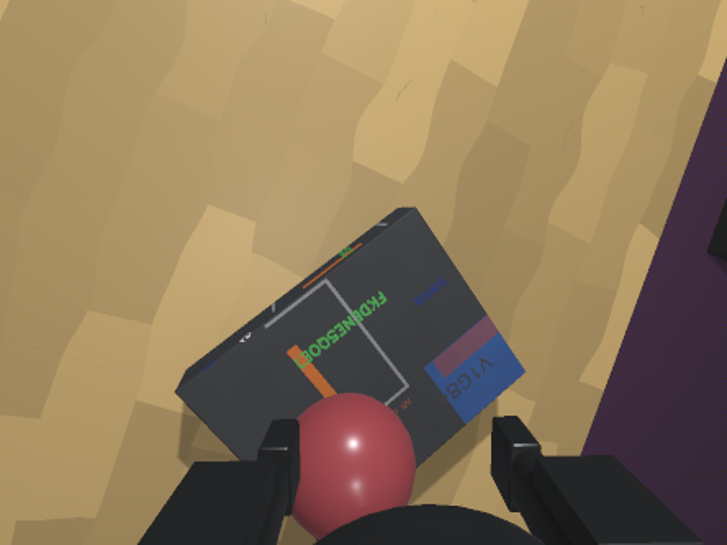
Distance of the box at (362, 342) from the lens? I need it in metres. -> 0.2 metres.
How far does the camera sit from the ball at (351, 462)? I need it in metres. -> 0.15 metres.
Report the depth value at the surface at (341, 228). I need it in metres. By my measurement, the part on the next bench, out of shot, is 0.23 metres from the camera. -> 0.22 metres.
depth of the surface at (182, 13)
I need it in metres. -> 0.19 metres.
